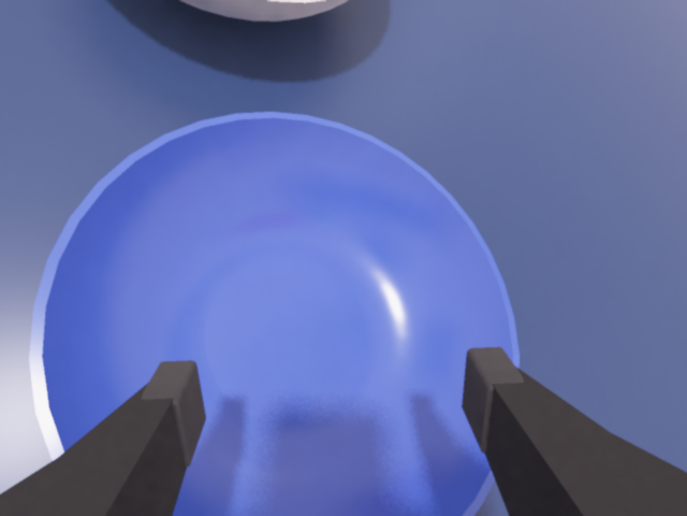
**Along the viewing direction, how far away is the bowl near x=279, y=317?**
18.5 centimeters.

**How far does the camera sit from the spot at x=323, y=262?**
20.1 centimeters.

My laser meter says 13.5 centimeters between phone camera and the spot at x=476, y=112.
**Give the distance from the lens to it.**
13.5 centimeters.

